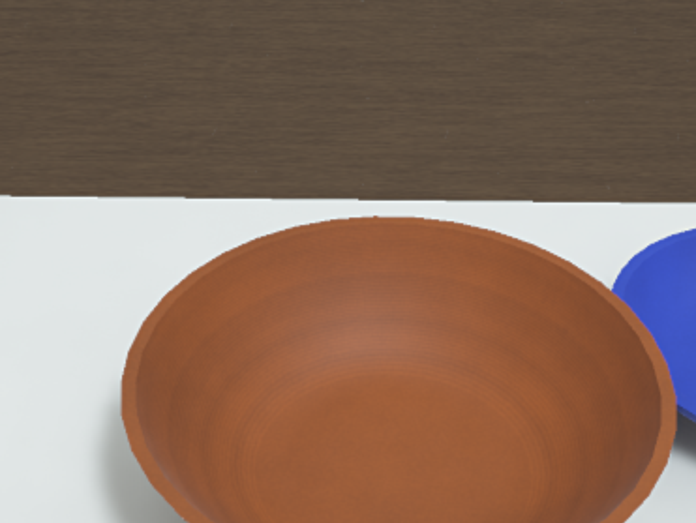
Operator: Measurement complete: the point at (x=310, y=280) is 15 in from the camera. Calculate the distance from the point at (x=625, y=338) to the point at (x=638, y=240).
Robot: Roughly 4.1 in.
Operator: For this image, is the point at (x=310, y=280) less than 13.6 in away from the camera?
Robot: No.
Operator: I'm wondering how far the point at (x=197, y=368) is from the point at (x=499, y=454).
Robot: Roughly 3.4 in.
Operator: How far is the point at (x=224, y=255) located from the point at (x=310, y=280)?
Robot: Roughly 1.1 in.
